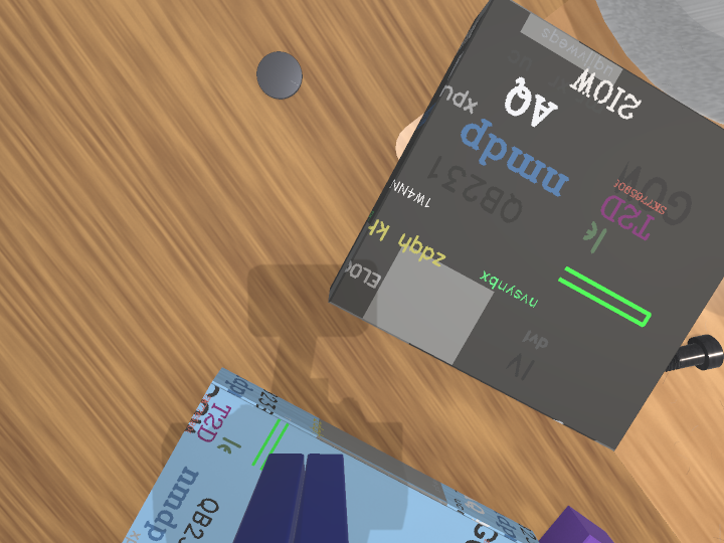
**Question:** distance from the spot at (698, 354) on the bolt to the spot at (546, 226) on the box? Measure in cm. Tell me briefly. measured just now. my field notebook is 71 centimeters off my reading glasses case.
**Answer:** I'd say 10.2 centimeters.

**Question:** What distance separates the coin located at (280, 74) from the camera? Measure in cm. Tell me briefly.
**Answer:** About 22.9 centimeters.

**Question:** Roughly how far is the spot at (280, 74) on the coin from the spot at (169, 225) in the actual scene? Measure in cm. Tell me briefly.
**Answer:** Estimated: 8.2 centimeters.

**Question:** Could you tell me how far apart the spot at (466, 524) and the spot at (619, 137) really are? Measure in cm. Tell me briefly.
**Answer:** Just about 17.7 centimeters.

